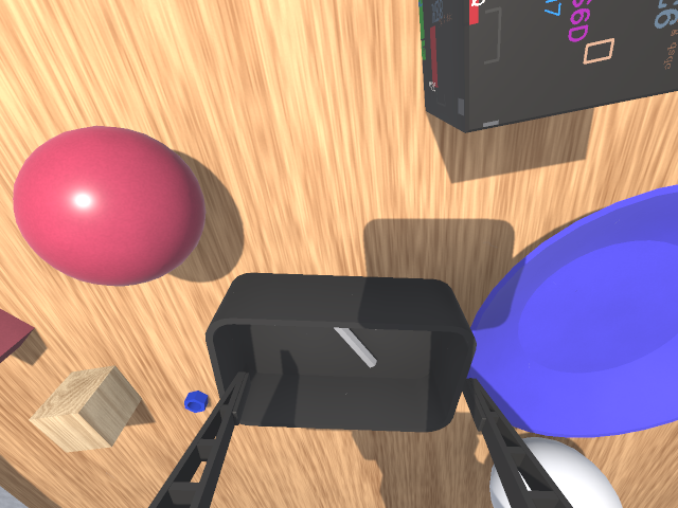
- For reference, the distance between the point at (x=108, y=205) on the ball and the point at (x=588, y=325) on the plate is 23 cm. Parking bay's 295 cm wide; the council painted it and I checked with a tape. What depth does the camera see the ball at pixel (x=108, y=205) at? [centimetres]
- 10 cm
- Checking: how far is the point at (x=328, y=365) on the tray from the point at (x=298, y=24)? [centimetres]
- 17 cm
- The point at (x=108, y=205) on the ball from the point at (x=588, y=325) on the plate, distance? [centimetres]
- 23 cm
